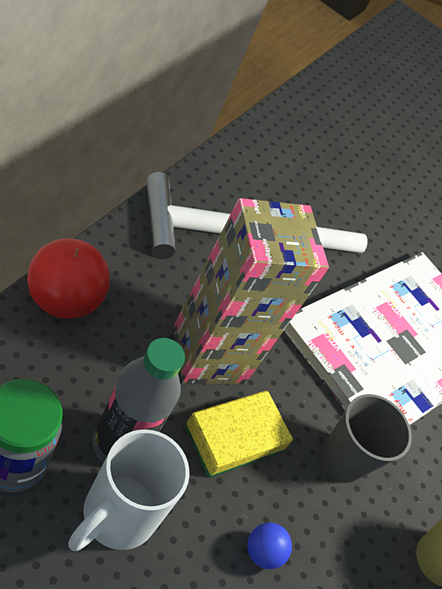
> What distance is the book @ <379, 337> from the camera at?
about 0.873 m
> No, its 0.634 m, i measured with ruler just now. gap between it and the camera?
0.634 m
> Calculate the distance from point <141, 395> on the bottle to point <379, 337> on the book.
about 0.267 m
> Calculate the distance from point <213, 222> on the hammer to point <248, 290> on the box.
about 0.184 m
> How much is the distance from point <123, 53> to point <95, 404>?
about 0.491 m
